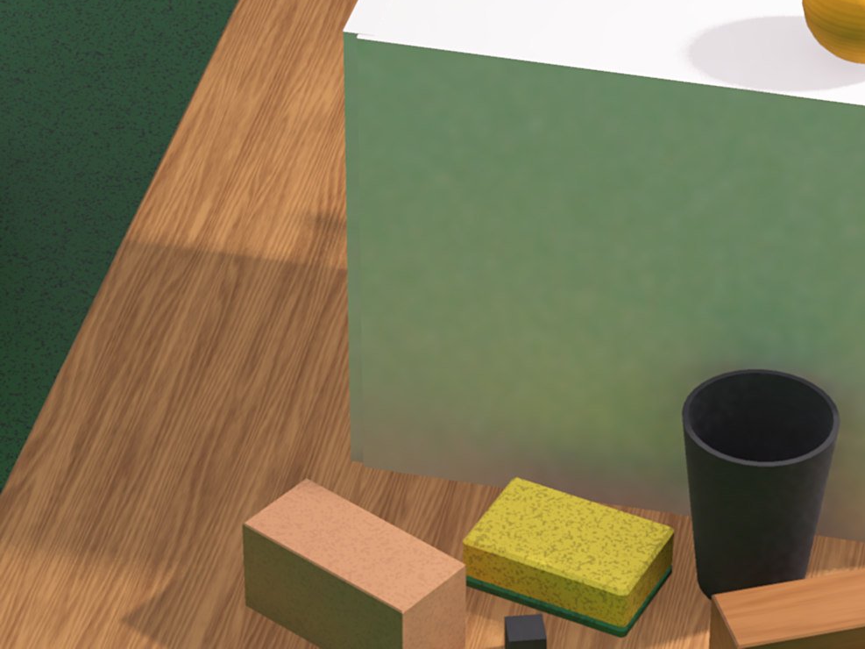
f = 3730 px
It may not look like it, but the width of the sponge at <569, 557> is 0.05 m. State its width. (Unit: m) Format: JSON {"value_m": 0.05}
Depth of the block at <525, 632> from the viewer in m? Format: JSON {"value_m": 1.43}
